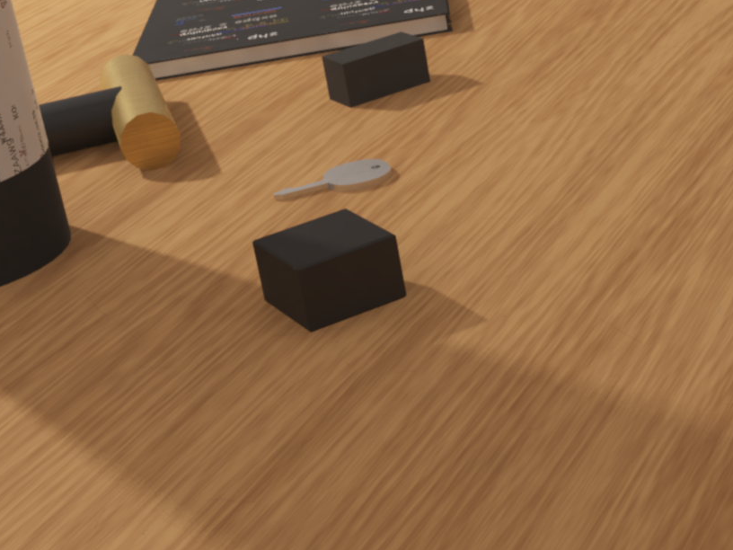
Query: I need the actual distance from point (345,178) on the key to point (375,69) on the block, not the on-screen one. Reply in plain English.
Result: Straight line: 0.114 metres.
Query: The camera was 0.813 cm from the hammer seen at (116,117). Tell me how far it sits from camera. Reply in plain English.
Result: That 0.813 cm doesn't fit this picture. I'd estimate 0.813 metres.
